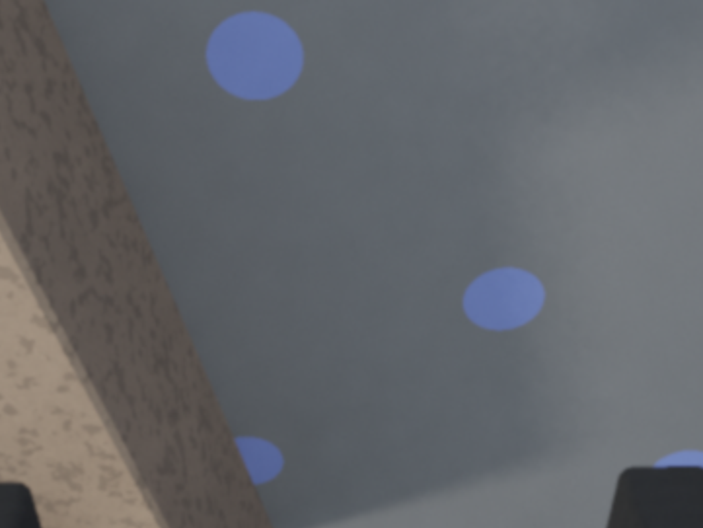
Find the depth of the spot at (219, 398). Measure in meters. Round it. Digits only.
0.17
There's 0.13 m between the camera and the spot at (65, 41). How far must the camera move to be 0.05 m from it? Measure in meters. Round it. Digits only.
0.08
